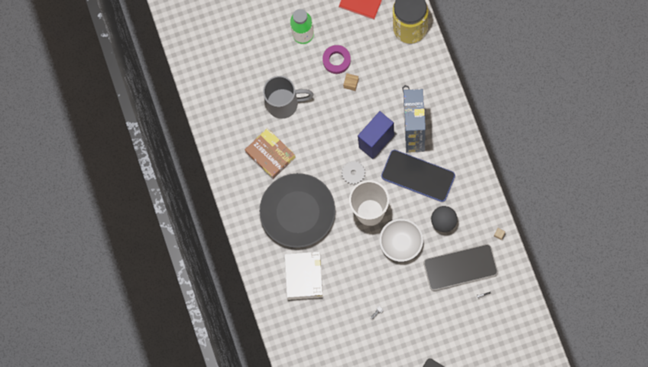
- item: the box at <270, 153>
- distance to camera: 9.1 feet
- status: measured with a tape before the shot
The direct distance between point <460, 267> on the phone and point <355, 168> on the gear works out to 0.8 feet.
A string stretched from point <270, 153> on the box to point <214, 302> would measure 1.2 feet.
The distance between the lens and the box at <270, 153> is 9.1 feet.
